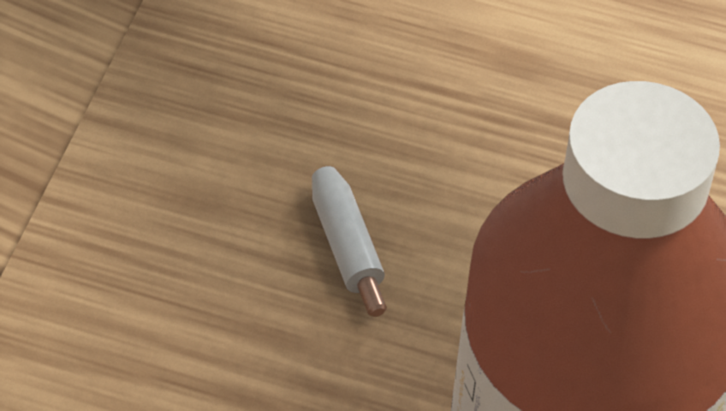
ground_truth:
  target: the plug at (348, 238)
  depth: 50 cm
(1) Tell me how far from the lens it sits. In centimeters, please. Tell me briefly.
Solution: The depth of the plug at (348, 238) is 50 cm.
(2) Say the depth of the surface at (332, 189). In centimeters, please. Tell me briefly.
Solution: The range from the camera to the surface at (332, 189) is 50.8 cm.
